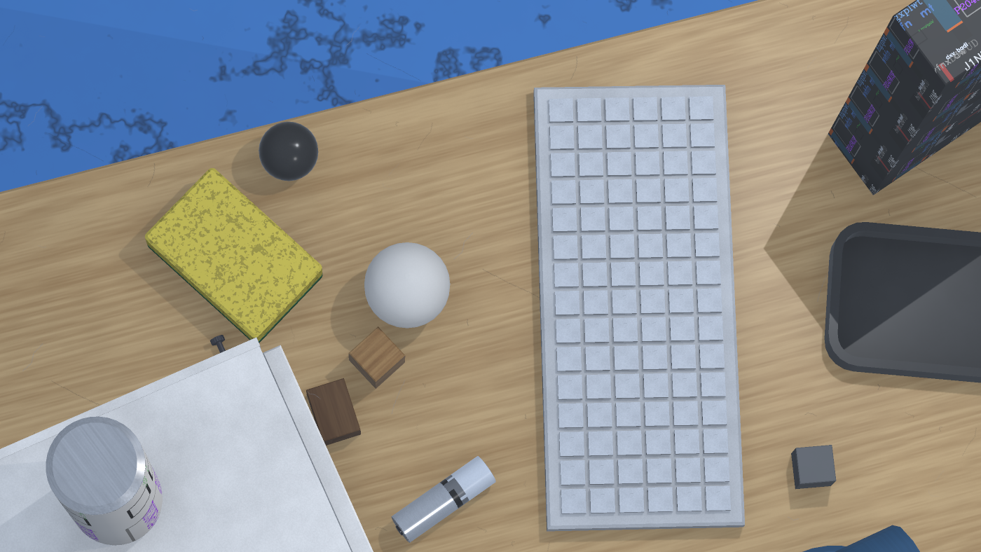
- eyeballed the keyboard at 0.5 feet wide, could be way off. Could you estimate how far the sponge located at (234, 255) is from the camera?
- 6.4 feet
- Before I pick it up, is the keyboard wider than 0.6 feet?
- no
